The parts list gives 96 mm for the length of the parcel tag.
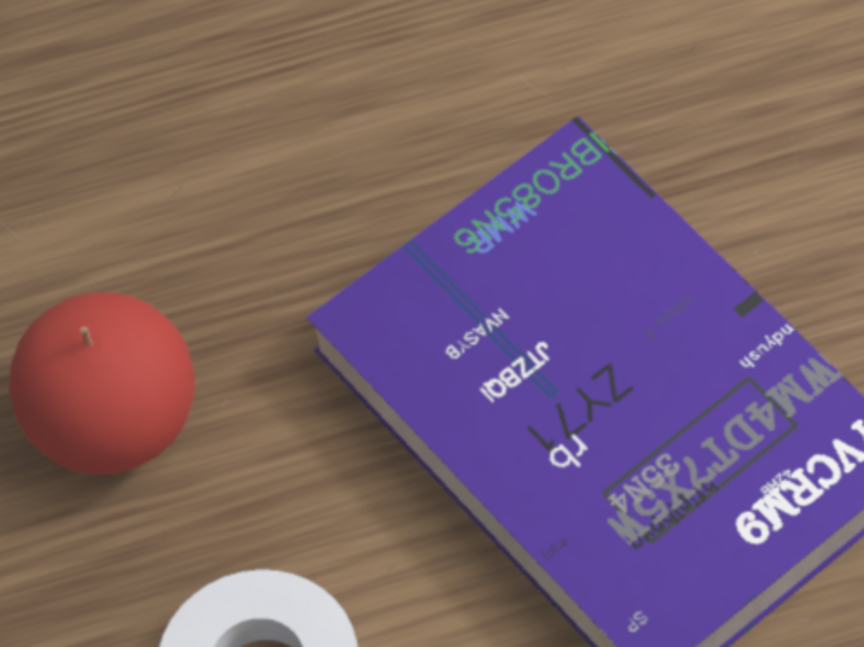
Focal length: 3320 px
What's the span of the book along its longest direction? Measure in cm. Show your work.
Distance from the camera ≈ 115.9 cm
Edges: (443, 216), (794, 591)
Span in pixels = sqrt((794 - 443)^2 + (591 - 216)^2) = 514 px
Real span = distance from the camera * span in pixels / focal length = 115.9 * 514 / 3320 = 17.9 cm
